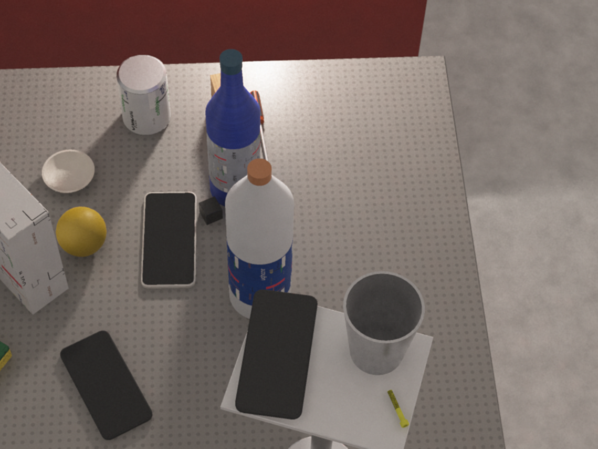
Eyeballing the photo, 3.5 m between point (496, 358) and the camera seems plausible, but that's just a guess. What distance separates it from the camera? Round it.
2.6 m
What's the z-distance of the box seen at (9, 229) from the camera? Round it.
1.6 m
